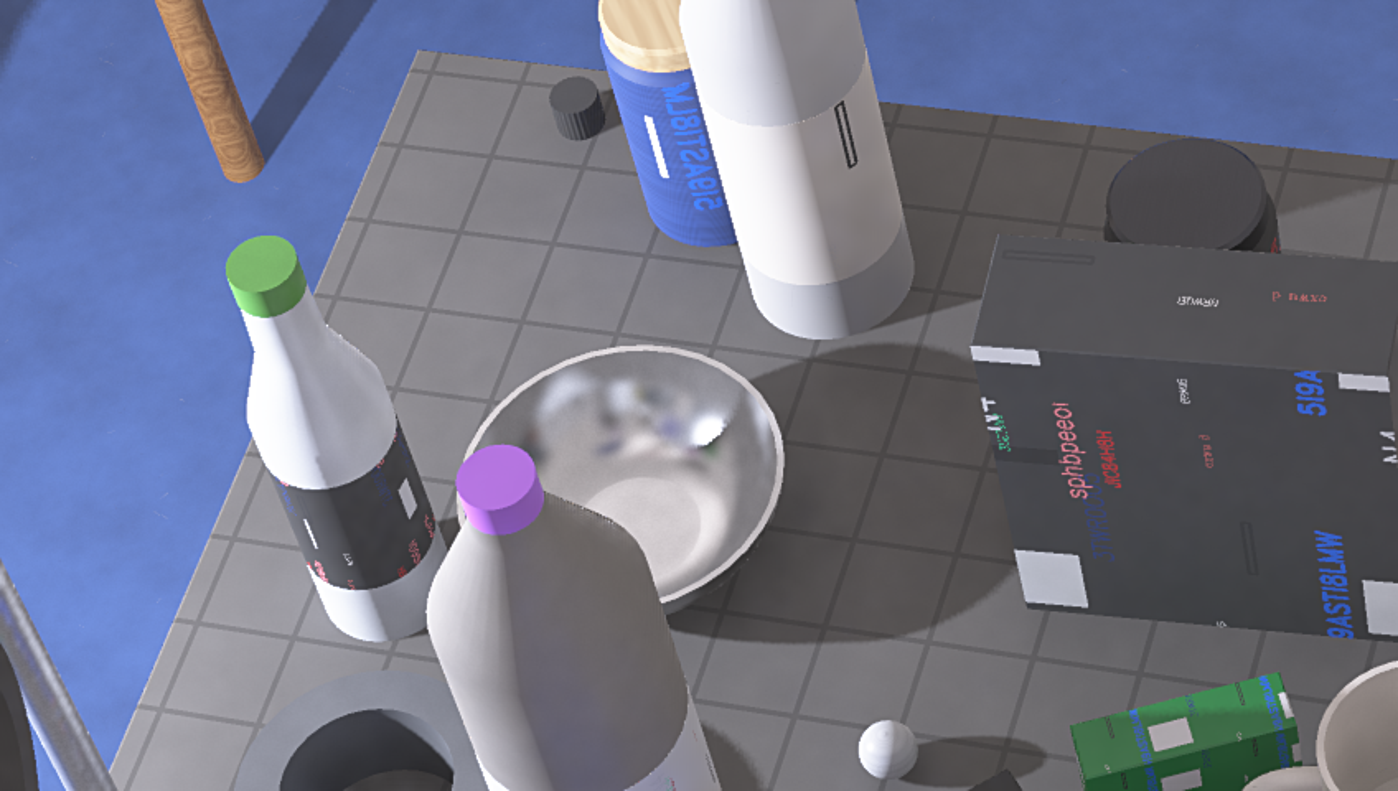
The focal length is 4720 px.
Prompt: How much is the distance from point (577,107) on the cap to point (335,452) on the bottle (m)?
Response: That's roughly 0.32 m.

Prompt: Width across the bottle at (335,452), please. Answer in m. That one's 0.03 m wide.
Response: 0.03 m wide.

